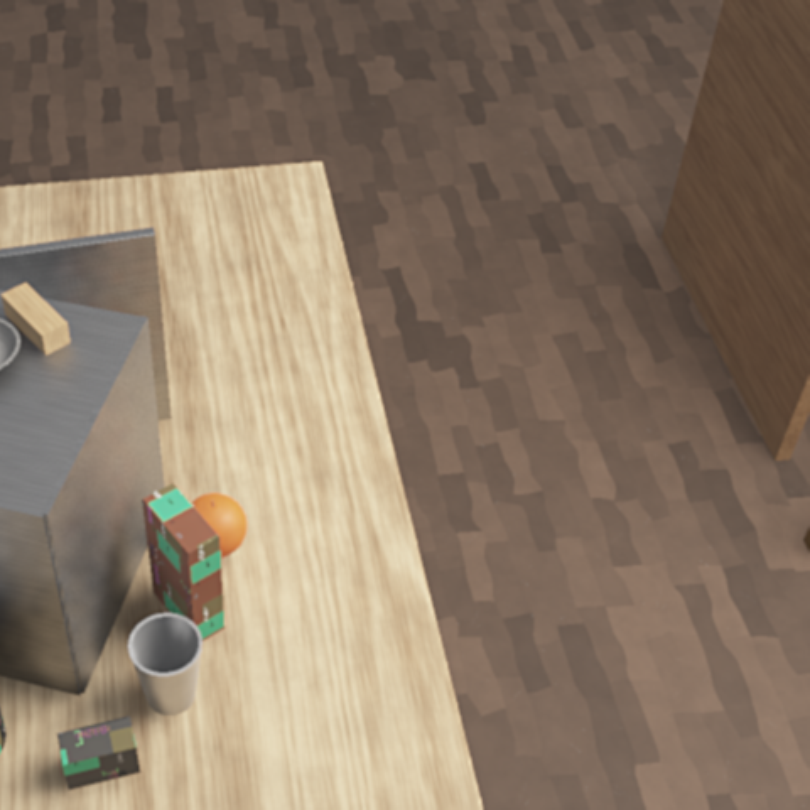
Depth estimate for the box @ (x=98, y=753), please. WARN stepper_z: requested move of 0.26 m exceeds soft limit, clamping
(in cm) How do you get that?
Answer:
Actual size ≈ 7.3 cm
Edge pixels: (63, 761), (135, 743)
Size in the image = sqrt((135 - 63)^2 + (761 - 743)^2) = 74 px
Focal length ≈ 1340 px
Distance from the camera = focal length * actual size / size in the image = 1340 * 7.3 / 74 = 132.2 cm
